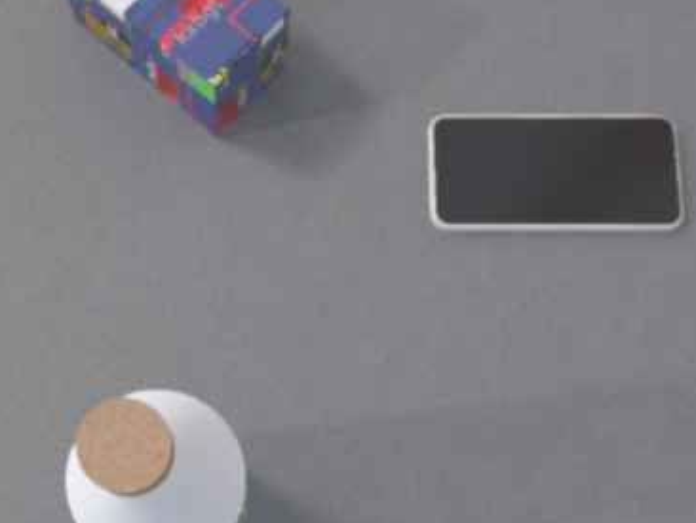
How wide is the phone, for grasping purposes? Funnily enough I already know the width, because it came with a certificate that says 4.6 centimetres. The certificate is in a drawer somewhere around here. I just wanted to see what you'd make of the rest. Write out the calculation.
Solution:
Physical size = 4.6 cm (given)
Answer: 4.6 cm
